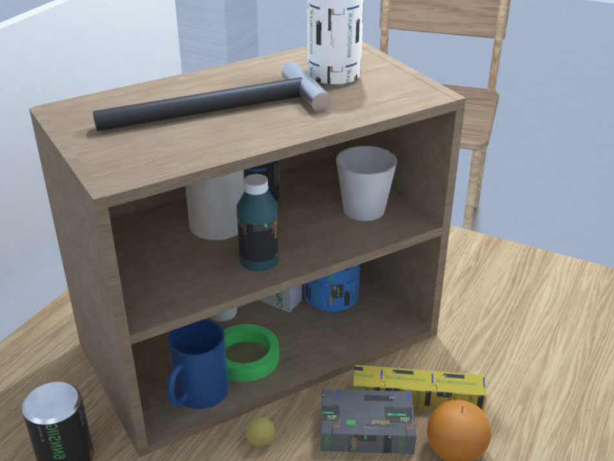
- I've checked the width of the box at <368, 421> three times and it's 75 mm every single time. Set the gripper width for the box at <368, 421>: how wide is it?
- From what you told me, 75 mm.
